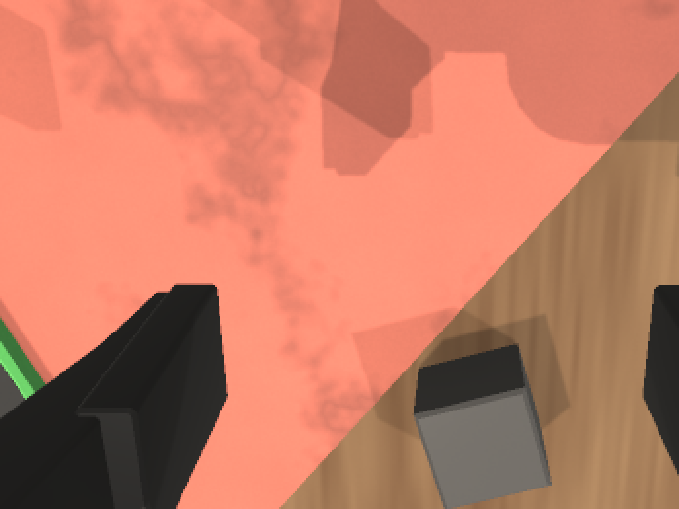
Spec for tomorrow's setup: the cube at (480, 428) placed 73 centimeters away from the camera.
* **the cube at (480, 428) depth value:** 17.9 centimeters
